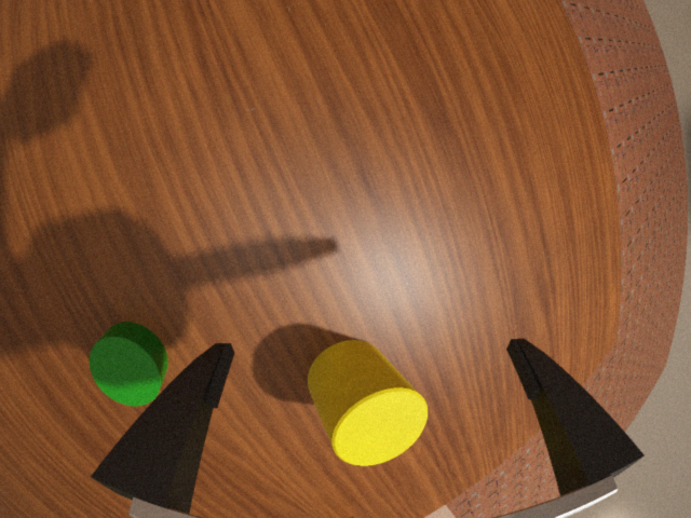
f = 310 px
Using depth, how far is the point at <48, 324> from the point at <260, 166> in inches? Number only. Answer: 6.4
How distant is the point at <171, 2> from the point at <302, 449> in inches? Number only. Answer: 11.7
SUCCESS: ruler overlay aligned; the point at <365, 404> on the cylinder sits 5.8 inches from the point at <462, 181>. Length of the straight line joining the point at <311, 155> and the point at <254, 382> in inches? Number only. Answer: 5.3
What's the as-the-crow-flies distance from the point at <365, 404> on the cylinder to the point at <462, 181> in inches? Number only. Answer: 5.8
